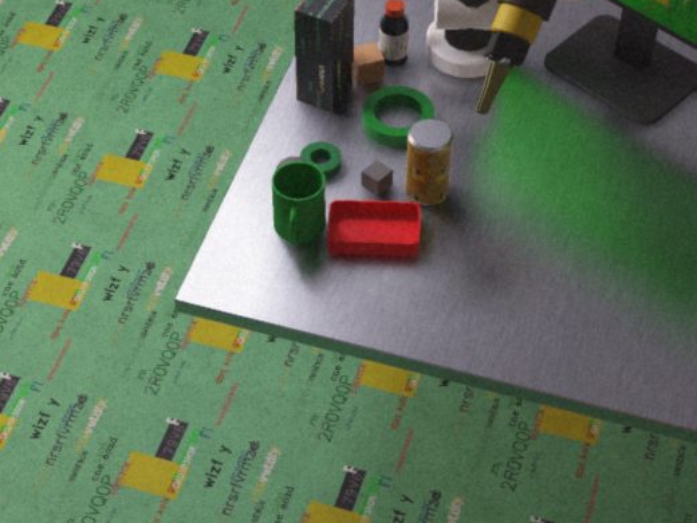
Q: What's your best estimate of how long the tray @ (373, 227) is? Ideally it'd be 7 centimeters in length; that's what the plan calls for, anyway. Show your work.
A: Depth ≈ 228.3 cm
Edges: (329, 226), (418, 229)
Size in the image = sqrt((418 - 329)^2 + (229 - 226)^2) = 89 px
Focal length ≈ 1540 px
Real size = depth * size in the image / focal length = 228.3 * 89 / 1540 = 13.2 cm
